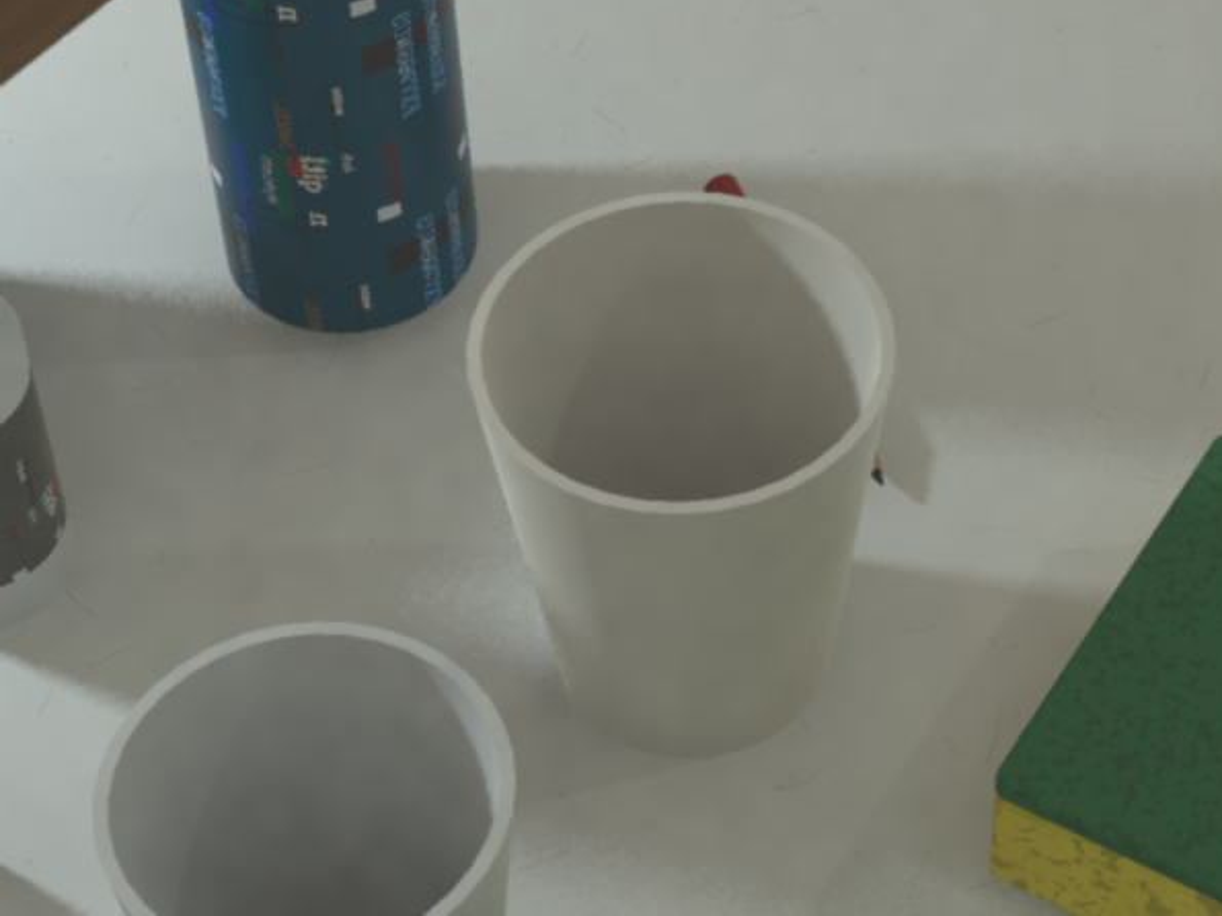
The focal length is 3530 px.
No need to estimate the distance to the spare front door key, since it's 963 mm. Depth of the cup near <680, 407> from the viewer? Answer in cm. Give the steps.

Real size ≈ 12.6 cm
Opposite edges: (631, 197), (796, 716)
Apparent size = √((796 - 631)² + (716 - 197)²) = 545 px
Distance = focal length · real size / apparent size = 3530 · 12.6 / 545 = 81.6 cm
